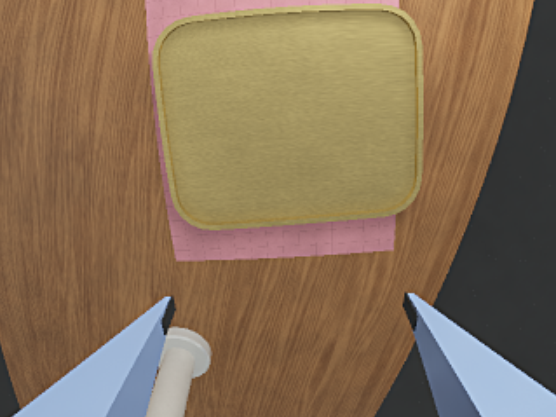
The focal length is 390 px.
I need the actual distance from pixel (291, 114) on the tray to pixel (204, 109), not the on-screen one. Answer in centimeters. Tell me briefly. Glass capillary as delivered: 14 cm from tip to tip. The direct distance between pixel (291, 114) on the tray and pixel (204, 109) works out to 9.7 centimeters.
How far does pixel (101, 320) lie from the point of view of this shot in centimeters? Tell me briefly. In camera coordinates, pixel (101, 320) has a depth of 54.1 centimeters.
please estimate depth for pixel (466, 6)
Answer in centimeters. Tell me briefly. Measured from the camera, pixel (466, 6) is 37.5 centimeters away.
